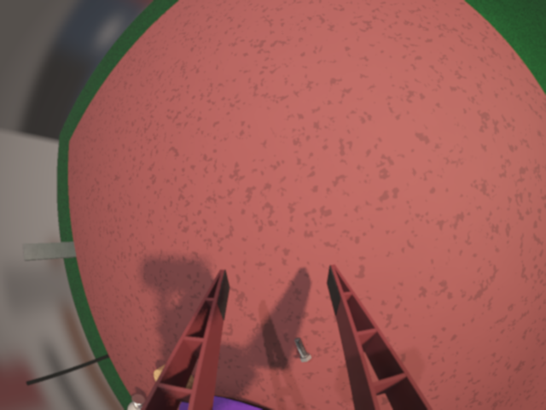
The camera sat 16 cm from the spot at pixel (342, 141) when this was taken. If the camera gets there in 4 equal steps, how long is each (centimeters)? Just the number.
4
